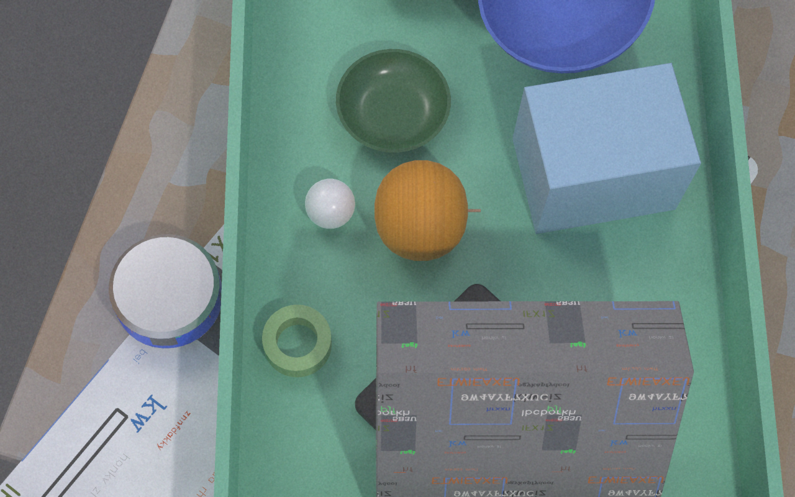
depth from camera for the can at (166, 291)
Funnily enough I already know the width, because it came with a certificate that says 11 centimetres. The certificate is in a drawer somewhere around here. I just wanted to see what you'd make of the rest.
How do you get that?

True span = 11.0 cm (your figure)
Edges: (113, 308), (218, 274)
Span in the image = √((218 − 113)² + (308 − 274)²) = 110 px
Focal length ≈ 1380 px
Depth = focal length × true span ÷ span in the image = 1380 × 11.0 ÷ 110 = 138.0 cm
